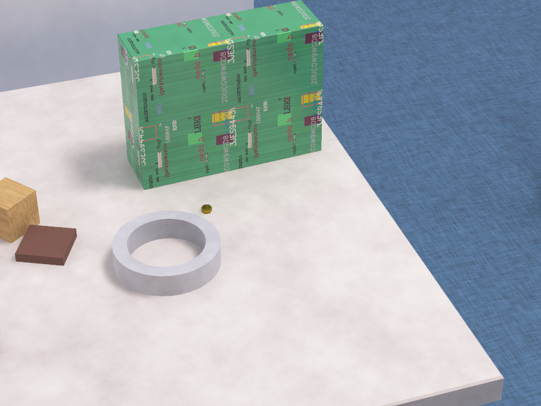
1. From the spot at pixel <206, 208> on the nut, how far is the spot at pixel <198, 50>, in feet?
0.5 ft
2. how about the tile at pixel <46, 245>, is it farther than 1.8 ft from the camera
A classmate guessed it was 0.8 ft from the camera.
yes
